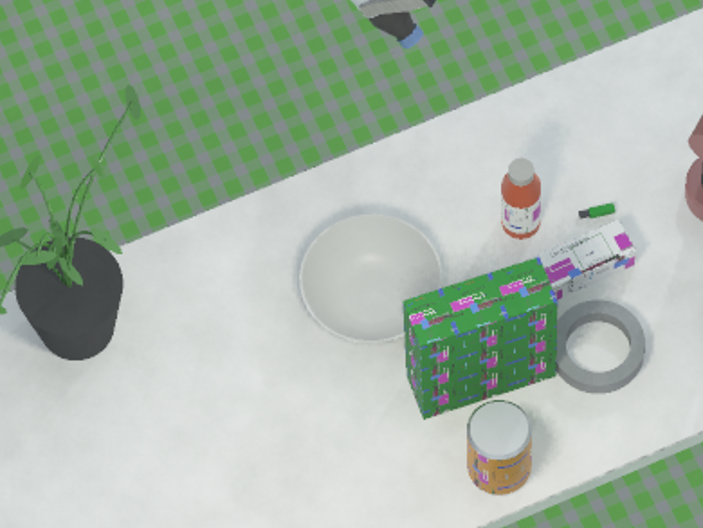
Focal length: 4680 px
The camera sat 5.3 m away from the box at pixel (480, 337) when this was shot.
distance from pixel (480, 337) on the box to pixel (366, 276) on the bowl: 0.3 m.
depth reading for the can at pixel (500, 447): 5.3 m.
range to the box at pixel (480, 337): 5.3 m.
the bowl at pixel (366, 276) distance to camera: 5.5 m.
